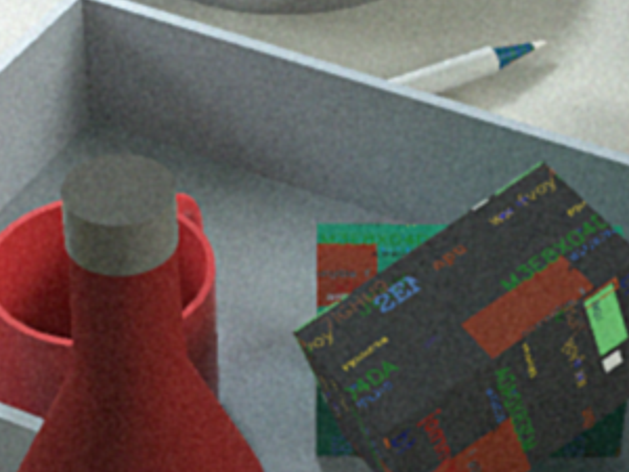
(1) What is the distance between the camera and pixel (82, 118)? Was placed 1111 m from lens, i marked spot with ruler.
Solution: I think there's been a mix-up: it looks like 1111mm, not 1111 m.
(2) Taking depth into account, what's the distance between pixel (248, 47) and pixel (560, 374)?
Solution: It comes to 274mm.
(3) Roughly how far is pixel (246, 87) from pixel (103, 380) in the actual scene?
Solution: Close to 447mm.
